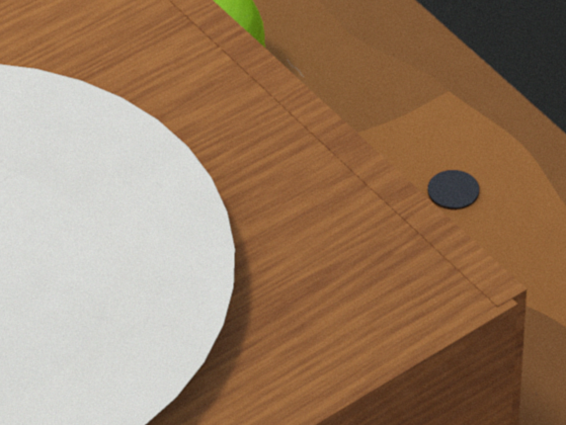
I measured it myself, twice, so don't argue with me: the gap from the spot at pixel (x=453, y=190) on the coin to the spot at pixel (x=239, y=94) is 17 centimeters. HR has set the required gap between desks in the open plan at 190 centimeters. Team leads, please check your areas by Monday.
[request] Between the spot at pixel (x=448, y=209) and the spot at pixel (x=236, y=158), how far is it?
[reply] Between the spot at pixel (x=236, y=158) and the spot at pixel (x=448, y=209), the distance is 18 centimeters.
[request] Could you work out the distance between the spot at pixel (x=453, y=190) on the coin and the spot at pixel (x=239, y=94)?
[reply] The straight-line distance between the spot at pixel (x=453, y=190) on the coin and the spot at pixel (x=239, y=94) is 17 centimeters.
